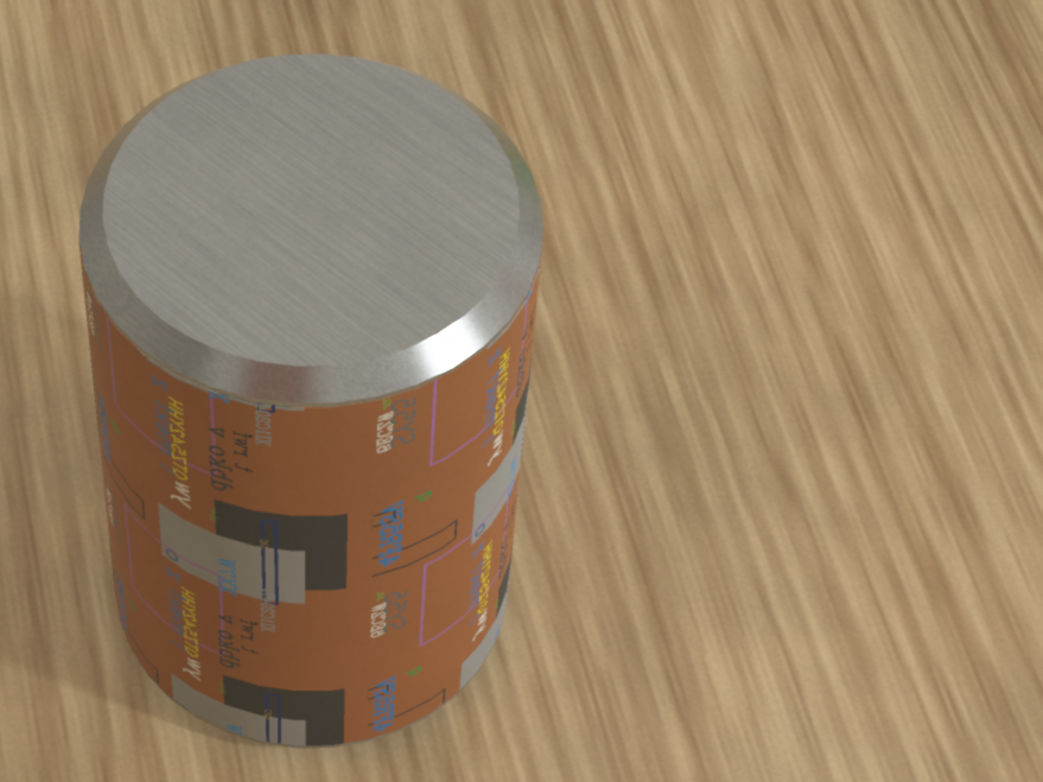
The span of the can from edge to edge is 0.071 m.
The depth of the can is 0.418 m.
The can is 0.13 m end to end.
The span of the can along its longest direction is 0.13 m.
